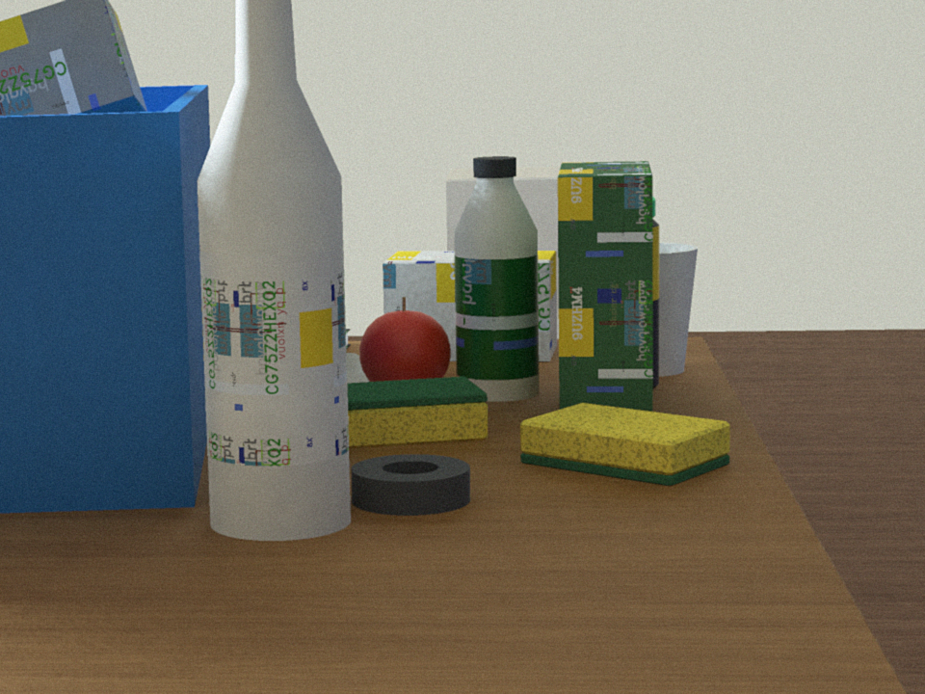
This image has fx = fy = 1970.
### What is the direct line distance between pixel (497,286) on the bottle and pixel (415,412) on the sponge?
about 0.16 metres

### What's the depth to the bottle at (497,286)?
about 1.36 metres

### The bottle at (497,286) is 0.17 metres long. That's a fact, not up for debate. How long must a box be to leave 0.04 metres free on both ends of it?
0.25 metres

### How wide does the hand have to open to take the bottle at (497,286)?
about 0.06 metres

